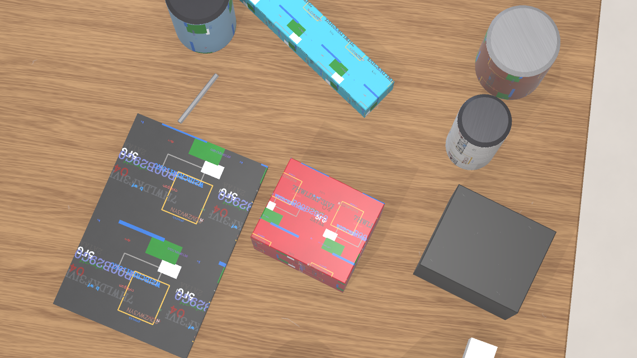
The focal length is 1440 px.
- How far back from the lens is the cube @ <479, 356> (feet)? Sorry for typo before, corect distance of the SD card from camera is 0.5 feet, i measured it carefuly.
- 4.8 feet
